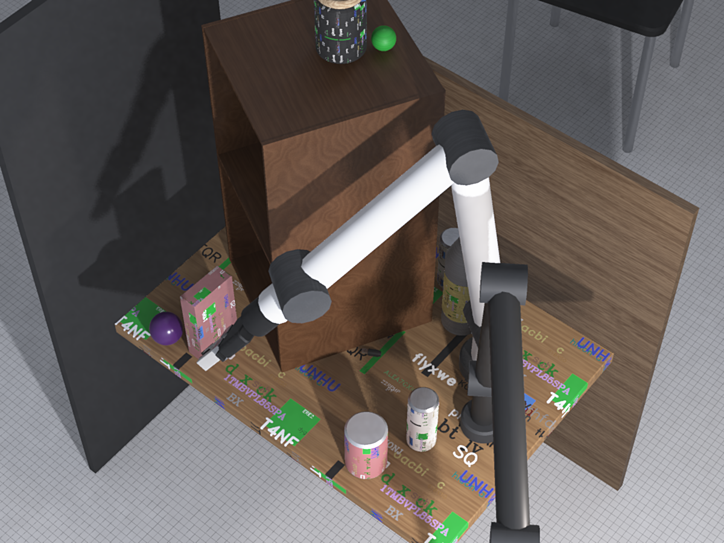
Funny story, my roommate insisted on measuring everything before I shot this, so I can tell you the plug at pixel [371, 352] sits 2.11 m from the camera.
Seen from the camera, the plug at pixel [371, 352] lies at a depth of 2.11 m.
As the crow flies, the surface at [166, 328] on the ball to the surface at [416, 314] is 0.36 m.
